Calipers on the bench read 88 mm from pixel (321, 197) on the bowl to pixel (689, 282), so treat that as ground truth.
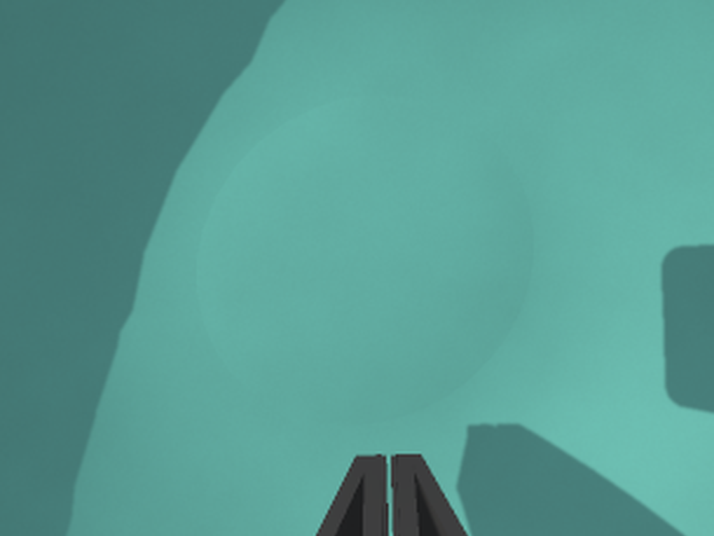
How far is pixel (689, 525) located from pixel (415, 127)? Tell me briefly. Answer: I get 112 mm.
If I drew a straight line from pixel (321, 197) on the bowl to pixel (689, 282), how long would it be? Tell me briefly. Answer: The stated value is 88 mm.
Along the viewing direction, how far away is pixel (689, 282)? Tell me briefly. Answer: It's 161 mm away.
